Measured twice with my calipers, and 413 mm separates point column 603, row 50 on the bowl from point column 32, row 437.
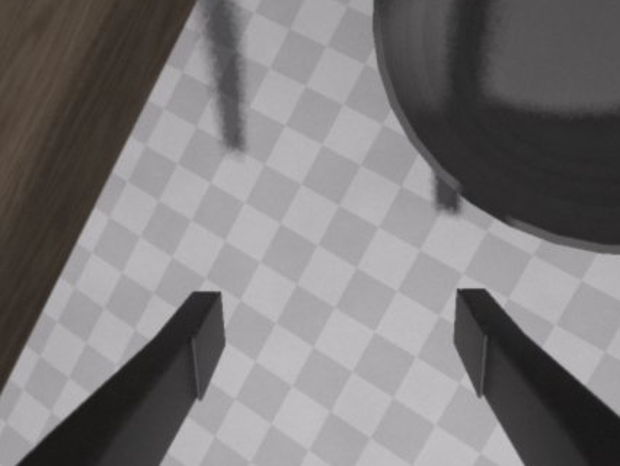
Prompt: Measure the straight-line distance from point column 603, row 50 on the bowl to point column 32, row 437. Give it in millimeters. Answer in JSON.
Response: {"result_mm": 413}

